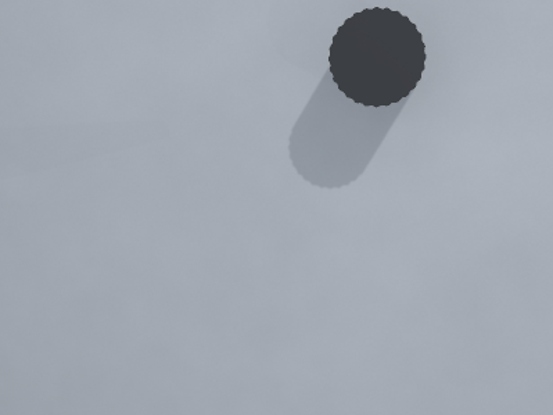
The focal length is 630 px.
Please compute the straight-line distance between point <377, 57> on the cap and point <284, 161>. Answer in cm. 6 centimetres
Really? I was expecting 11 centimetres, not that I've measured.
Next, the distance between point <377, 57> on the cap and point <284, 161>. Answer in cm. 6 centimetres
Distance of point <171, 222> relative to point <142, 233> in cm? 1.4 centimetres
